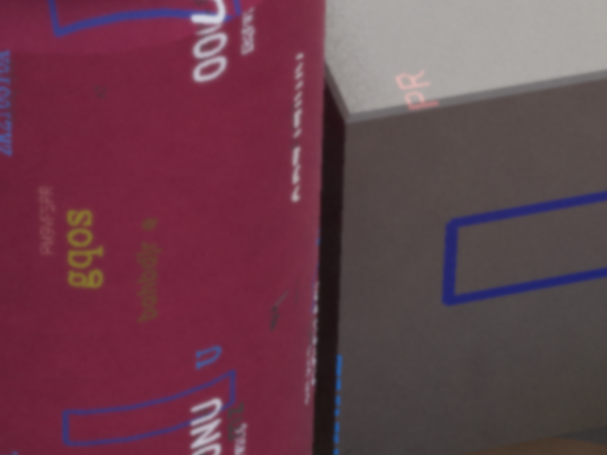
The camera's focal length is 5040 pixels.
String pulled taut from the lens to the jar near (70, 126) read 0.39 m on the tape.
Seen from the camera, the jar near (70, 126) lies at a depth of 0.39 m.
